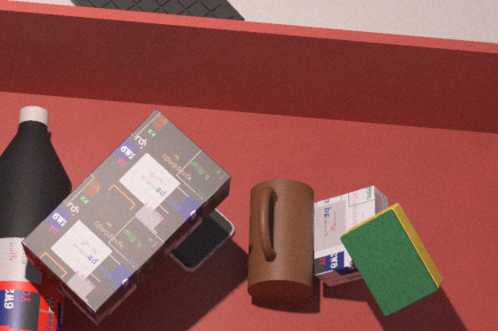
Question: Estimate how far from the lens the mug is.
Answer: Around 4.9 ft.

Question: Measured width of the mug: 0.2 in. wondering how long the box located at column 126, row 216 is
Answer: That's around 0.6 ft.

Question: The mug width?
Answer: Roughly 0.2 ft. The 0.2 in figure must have the wrong number or unit.

